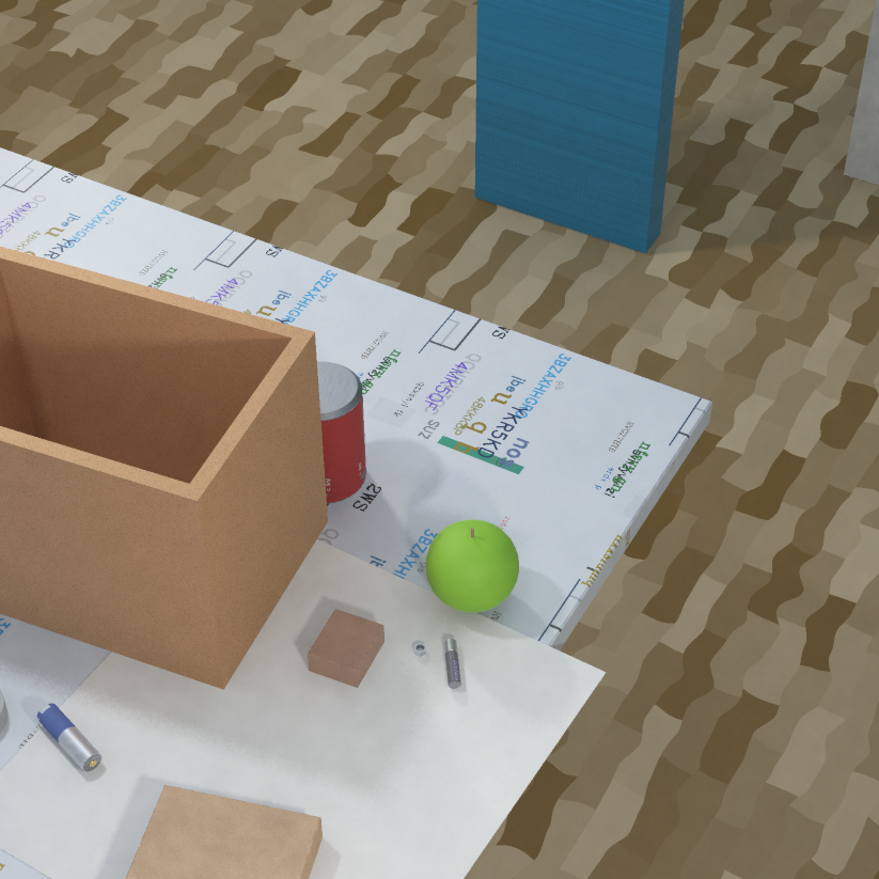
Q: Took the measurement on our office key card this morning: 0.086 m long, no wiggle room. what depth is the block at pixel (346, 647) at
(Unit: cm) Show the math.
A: True size ≈ 4.9 cm
Edge pixels: (320, 633), (371, 662)
Apparent size = √((371 - 320)² + (662 - 633)²) = 59 px
Focal length ≈ 1840 px
Depth = focal length × true size / apparent size = 1840 × 4.9 / 59 = 152.8 cm
